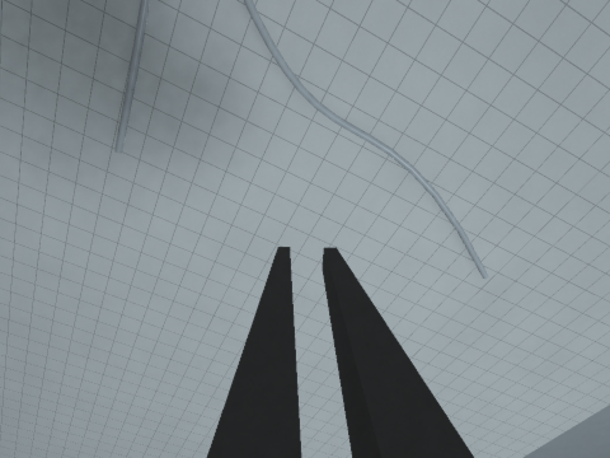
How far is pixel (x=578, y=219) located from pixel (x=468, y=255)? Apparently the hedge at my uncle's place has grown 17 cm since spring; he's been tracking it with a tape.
7.6 cm
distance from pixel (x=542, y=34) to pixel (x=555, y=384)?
31.8 cm
